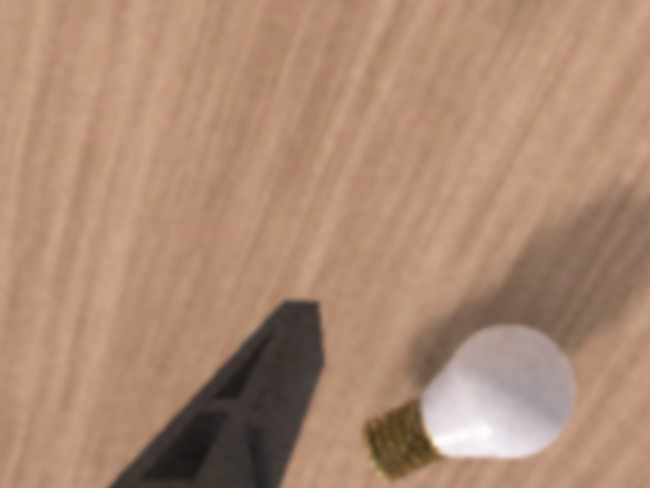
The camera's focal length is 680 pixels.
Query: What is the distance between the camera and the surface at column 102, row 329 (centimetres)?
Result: 15 cm
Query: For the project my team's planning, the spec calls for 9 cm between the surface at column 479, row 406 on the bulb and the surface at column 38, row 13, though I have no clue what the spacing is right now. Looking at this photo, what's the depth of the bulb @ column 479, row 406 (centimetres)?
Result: 11.8 cm
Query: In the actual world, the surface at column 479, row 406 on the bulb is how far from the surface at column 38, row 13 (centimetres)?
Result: 9.8 cm
